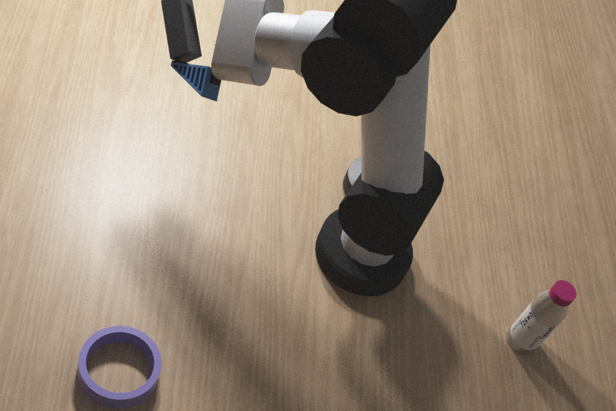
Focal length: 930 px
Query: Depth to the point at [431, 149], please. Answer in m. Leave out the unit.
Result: 1.413
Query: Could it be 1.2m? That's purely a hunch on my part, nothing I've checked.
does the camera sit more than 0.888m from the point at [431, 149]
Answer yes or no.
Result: Yes.
